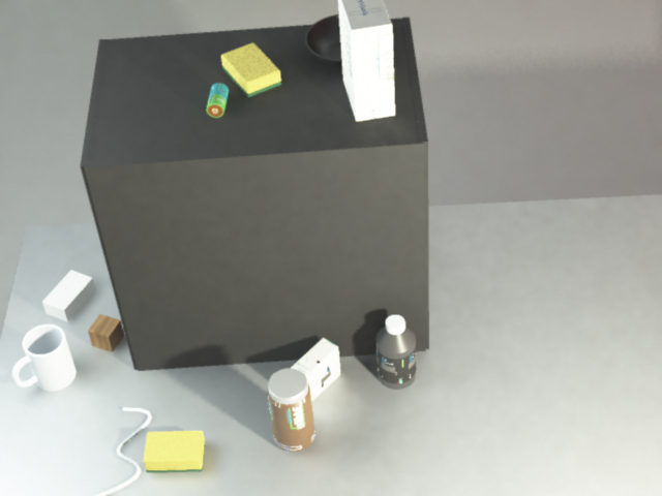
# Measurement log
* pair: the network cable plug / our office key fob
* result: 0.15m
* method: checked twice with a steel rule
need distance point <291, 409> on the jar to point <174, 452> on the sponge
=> 0.21m
